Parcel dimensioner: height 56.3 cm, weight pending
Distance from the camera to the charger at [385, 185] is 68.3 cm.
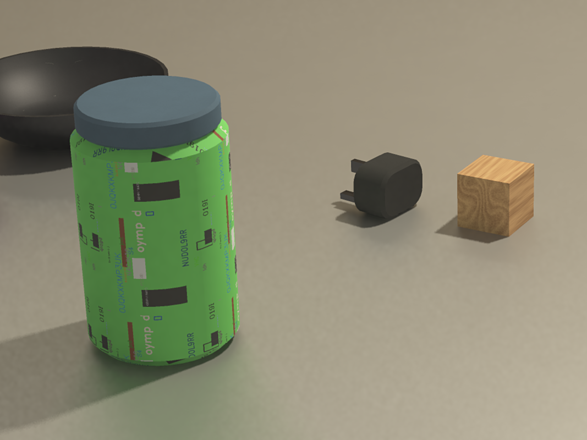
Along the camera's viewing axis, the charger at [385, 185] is 68.3 cm out.
